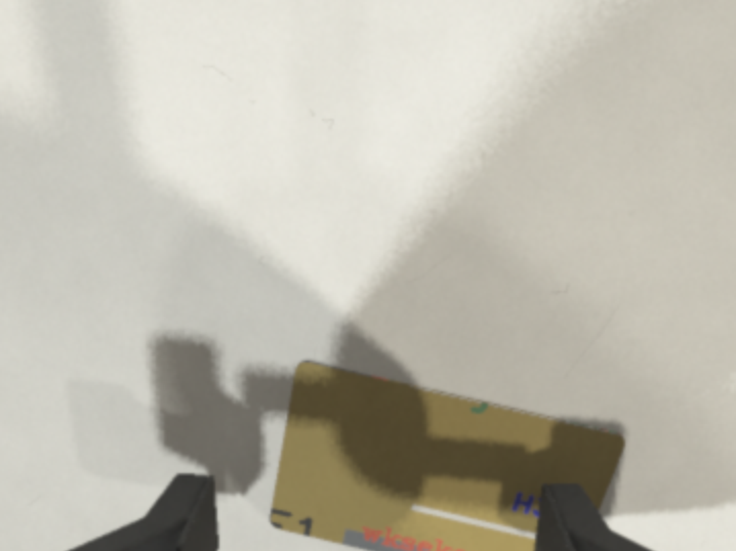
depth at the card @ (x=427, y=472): 16.1cm
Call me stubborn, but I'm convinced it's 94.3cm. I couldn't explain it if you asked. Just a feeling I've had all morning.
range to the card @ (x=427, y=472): 16.1cm
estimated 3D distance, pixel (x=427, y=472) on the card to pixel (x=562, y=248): 6.8cm
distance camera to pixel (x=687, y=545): 15.9cm
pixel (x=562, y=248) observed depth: 14.1cm
